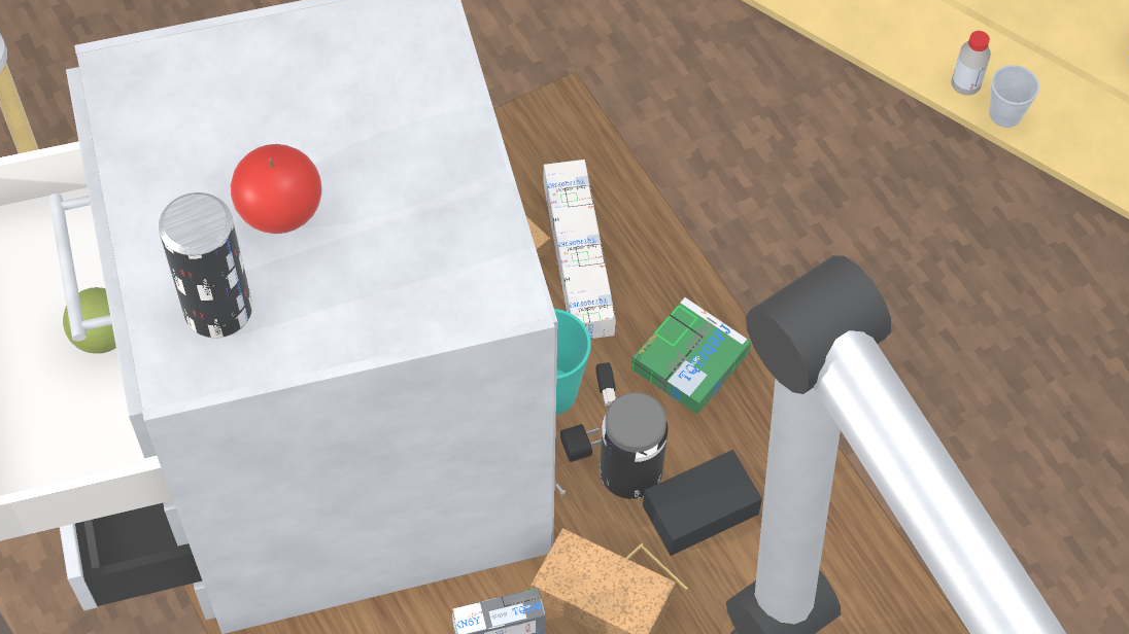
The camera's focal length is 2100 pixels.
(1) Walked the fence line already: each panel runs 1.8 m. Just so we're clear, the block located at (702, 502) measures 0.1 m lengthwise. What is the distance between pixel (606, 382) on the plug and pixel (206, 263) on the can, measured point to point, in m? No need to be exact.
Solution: 0.6
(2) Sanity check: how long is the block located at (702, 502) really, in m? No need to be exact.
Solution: 0.1
